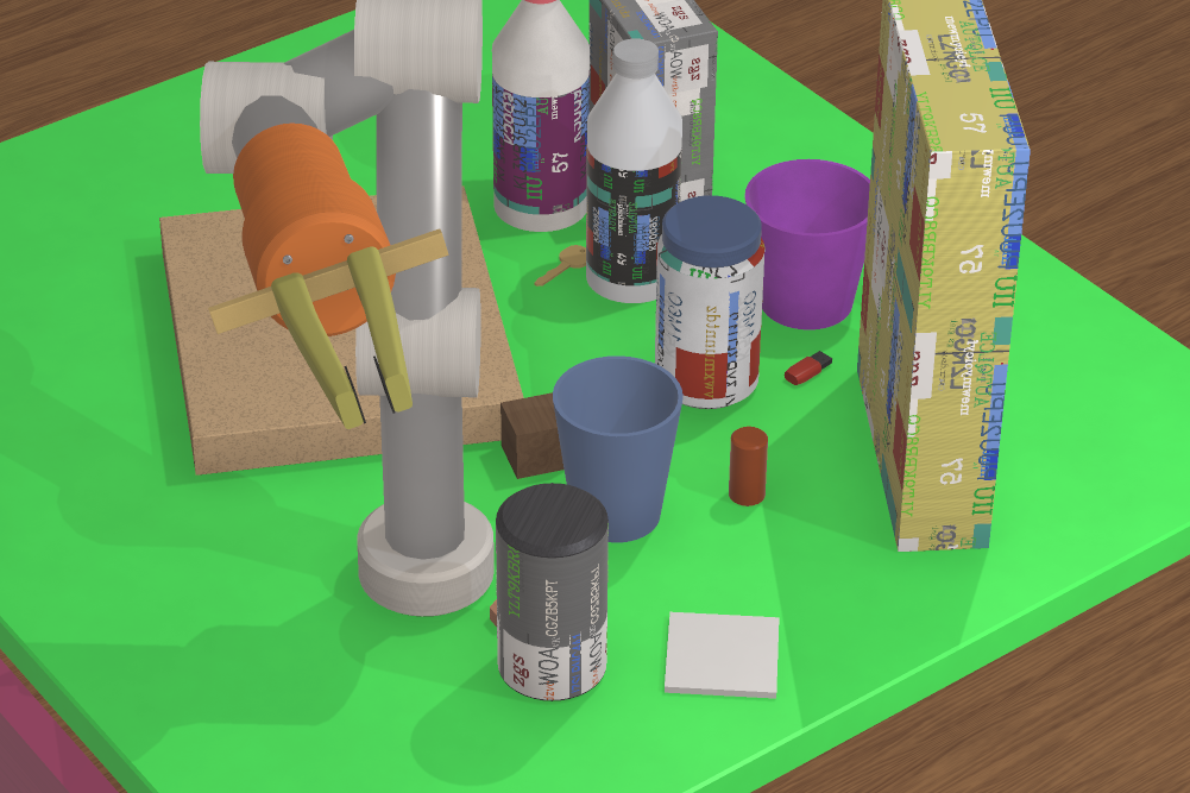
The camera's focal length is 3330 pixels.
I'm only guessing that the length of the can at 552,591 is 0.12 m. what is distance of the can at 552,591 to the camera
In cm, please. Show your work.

Real size ~ 13.3 cm
Edge pixels: (552, 483), (552, 700)
Apparent size = 700 - 483 = 217 px
Depth = focal length * real size / apparent size = 3330 * 13.3 / 217 = 204.1 cm
